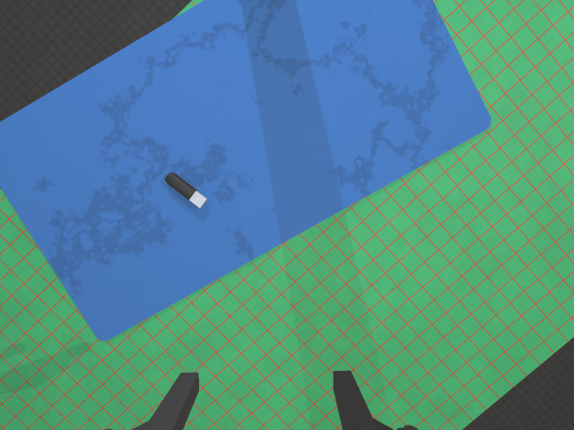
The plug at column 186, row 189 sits 42.1 centimetres from the camera.
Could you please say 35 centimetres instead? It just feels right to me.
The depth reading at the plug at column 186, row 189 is 42.1 centimetres.
